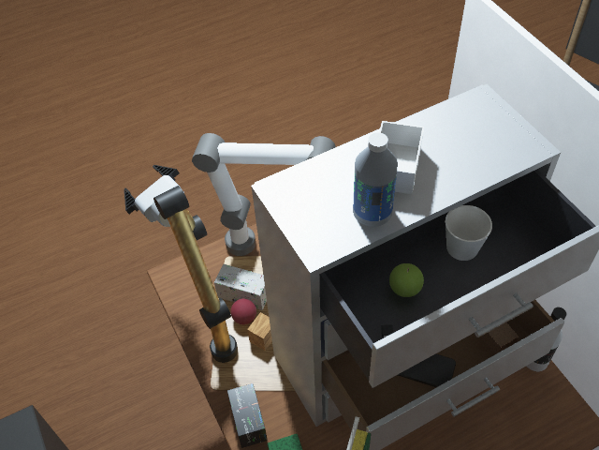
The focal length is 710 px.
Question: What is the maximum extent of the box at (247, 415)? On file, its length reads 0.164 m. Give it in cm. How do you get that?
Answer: Real size ≈ 16.4 cm (given)
Answer: 16.4 cm
